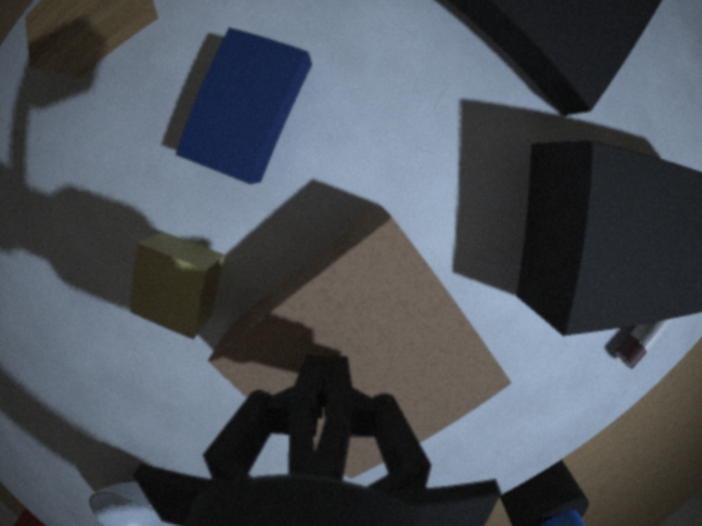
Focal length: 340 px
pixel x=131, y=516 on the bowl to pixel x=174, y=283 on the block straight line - 29.9 cm
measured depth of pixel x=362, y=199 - 16.5 cm
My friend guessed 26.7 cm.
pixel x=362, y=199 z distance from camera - 16.5 cm
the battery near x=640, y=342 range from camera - 17.8 cm
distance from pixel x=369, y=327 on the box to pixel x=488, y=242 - 8.3 cm
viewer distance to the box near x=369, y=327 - 14.1 cm
